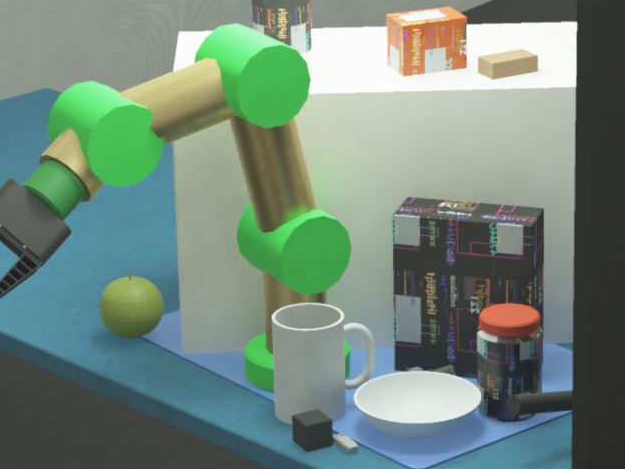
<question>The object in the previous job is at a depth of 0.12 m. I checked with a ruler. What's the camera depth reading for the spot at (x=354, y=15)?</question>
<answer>7.25 m.</answer>
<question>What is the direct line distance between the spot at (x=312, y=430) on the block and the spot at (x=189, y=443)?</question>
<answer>2.12 m.</answer>
